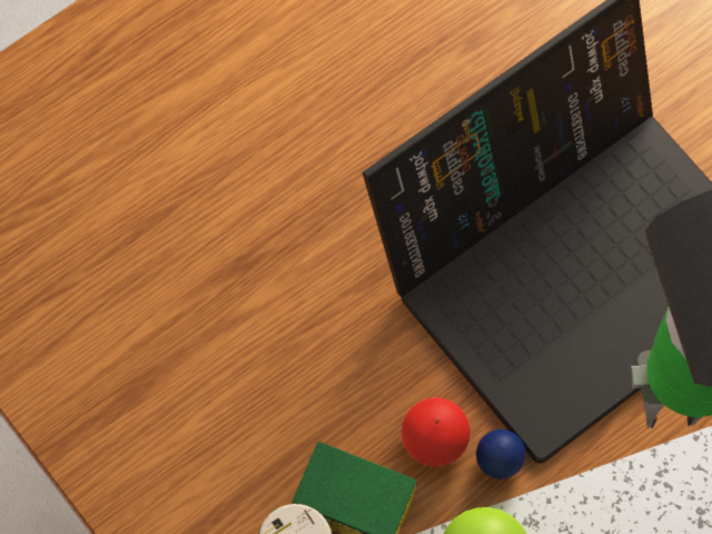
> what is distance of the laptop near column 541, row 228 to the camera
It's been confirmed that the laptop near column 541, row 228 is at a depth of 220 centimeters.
220 centimeters.
